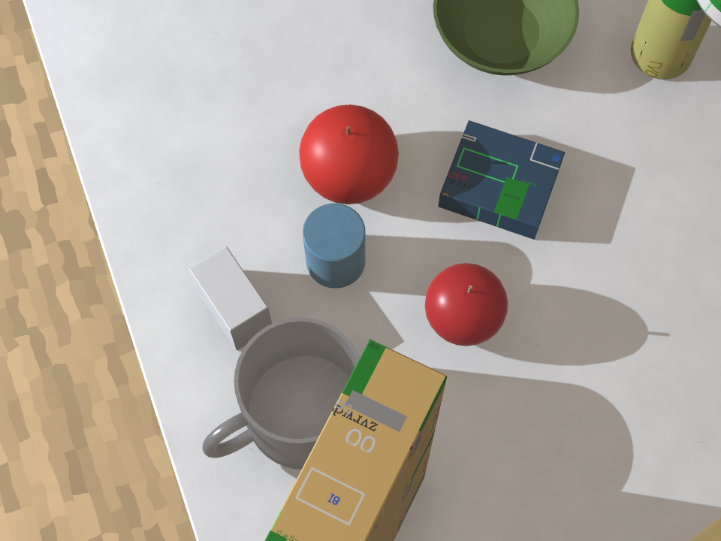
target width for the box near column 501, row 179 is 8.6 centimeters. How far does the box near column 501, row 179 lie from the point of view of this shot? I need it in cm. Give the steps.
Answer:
Physical size ≈ 8.2 cm
Opposite edges: (452, 162), (549, 195)
Apparent size = √((549 − 452)² + (195 − 162)²) = 102 px
Focal length ≈ 1230 px
Depth = focal length × physical size ÷ apparent size = 1230 × 8.2 ÷ 102 = 98.9 cm
